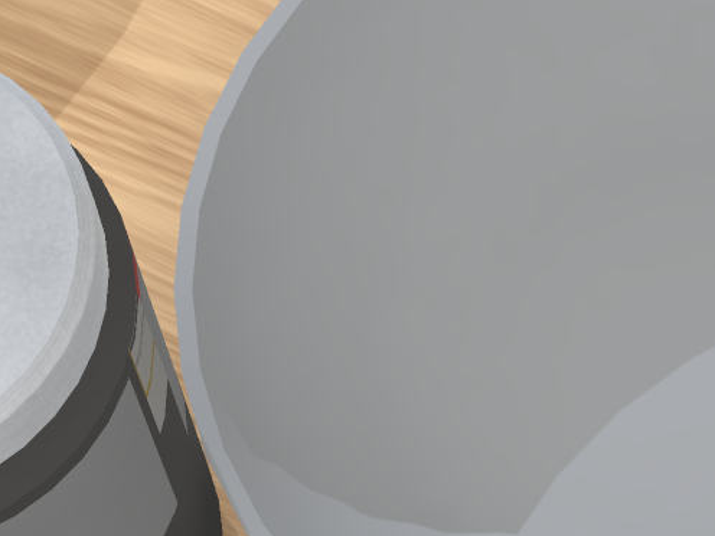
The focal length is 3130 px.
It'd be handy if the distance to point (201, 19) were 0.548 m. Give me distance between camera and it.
0.567 m.

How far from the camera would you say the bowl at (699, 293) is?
0.534 m.

